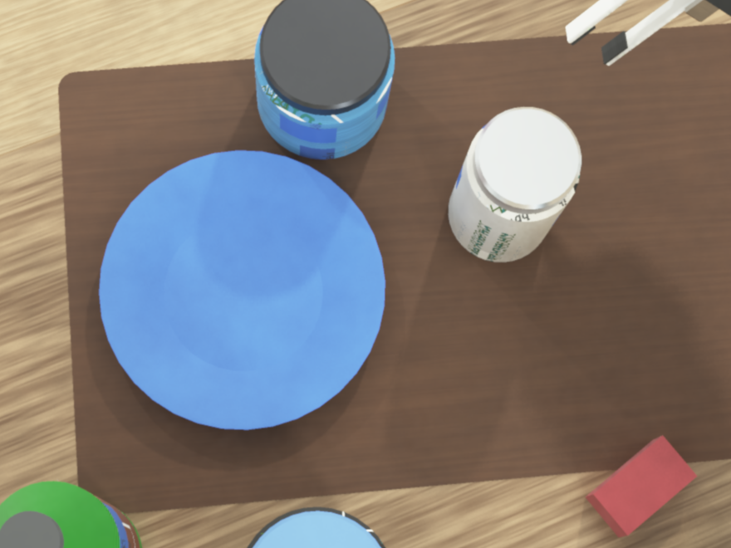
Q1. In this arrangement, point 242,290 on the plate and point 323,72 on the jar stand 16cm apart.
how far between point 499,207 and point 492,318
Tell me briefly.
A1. It comes to 12.5cm.

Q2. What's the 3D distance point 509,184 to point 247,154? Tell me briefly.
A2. It comes to 19.9cm.

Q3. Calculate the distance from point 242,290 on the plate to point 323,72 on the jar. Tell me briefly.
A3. 16cm

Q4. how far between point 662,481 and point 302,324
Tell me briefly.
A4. 25.1cm

